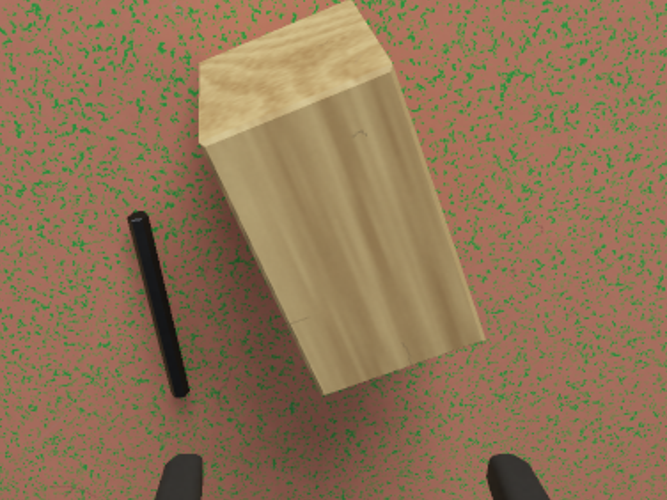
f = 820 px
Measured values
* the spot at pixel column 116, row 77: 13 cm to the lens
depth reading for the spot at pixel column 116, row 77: 13 cm
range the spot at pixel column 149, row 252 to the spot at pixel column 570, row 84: 7.7 cm
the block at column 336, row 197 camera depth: 10.9 cm
